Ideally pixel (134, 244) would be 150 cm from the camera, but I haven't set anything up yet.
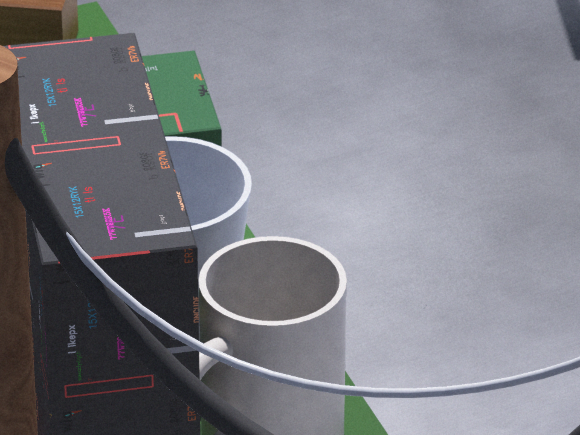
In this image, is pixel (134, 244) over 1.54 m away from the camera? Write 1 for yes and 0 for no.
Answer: 0
